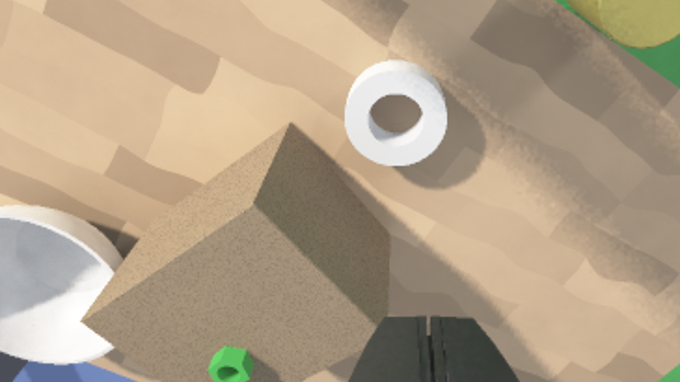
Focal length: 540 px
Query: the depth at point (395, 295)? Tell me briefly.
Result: Point (395, 295) is at a depth of 39.2 centimeters.
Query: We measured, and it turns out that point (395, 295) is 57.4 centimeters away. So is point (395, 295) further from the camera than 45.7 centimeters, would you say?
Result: yes
